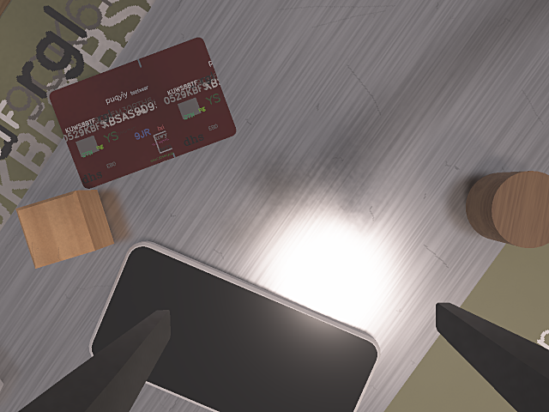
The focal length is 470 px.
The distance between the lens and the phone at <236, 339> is 245 millimeters.
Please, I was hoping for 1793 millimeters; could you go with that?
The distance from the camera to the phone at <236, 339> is 245 millimeters.
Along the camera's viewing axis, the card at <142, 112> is 247 millimeters out.
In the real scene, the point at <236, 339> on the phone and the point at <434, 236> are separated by 117 millimeters, point to point.
